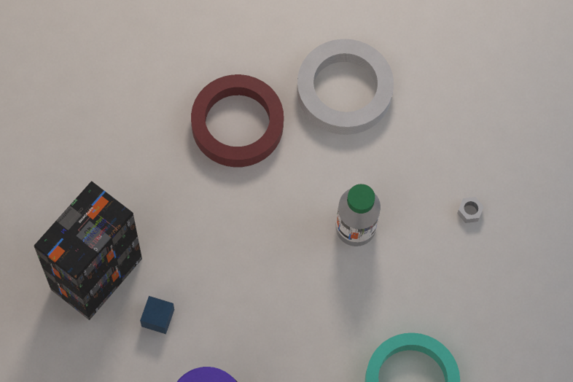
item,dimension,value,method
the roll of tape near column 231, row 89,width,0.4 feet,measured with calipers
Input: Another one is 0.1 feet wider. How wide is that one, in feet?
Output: 0.5 feet
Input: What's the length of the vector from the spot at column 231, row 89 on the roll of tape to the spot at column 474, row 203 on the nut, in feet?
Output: Roughly 1.2 feet
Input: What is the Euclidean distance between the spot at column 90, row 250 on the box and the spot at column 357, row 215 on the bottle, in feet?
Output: Roughly 1.1 feet
